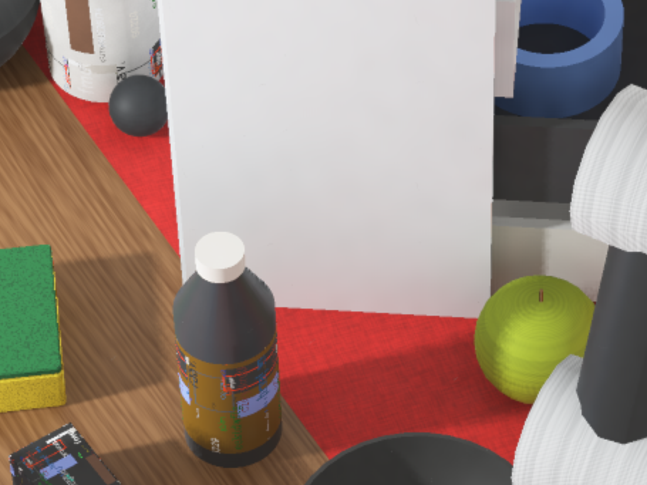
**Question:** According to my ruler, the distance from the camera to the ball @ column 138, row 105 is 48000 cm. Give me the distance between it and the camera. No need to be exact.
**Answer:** 48000 cm can't be right. It looks like about 231 cm.

